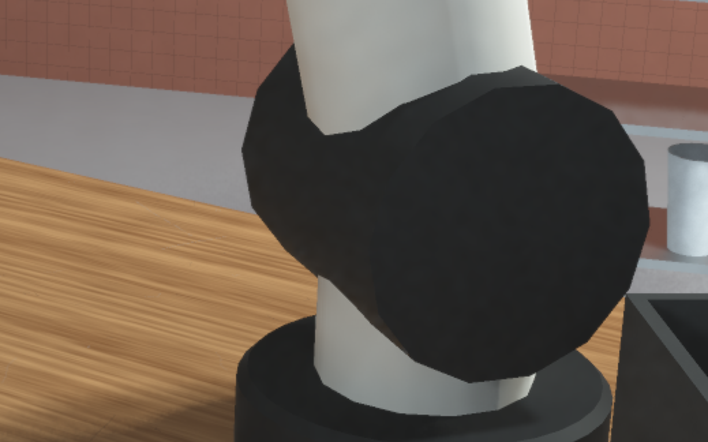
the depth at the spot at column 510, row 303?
About 69 cm.
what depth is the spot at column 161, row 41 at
About 389 cm.
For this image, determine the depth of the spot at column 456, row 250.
About 68 cm.
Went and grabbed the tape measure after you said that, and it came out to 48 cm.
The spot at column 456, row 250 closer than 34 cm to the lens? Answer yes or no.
No.
